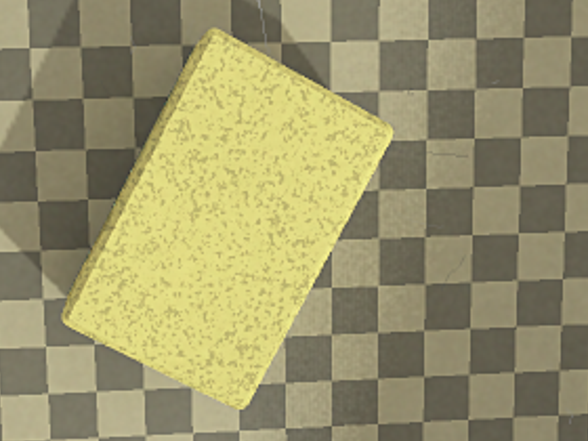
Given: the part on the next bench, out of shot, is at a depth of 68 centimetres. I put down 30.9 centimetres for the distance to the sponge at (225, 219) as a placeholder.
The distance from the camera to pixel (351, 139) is 26.9 centimetres.
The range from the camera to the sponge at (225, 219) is 26.5 centimetres.
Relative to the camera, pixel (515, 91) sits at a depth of 32 centimetres.
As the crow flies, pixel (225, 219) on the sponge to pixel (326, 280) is 5.9 centimetres.
